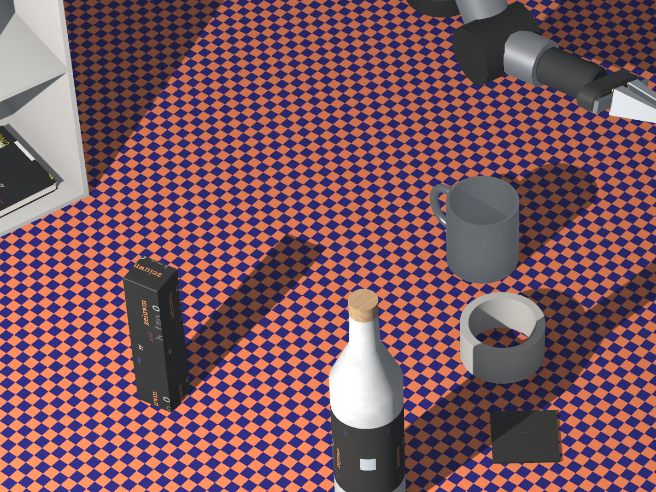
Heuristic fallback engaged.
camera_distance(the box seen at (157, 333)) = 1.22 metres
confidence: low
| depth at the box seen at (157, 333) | 2.89 metres. |
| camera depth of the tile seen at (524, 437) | 2.93 metres. |
